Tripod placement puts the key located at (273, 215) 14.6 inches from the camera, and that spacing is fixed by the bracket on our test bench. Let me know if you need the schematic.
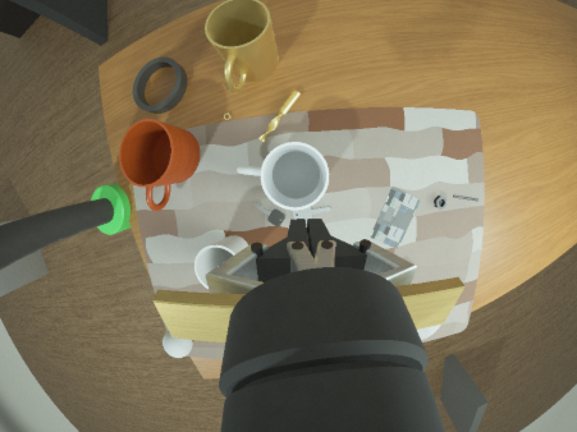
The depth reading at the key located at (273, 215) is 14.6 inches.
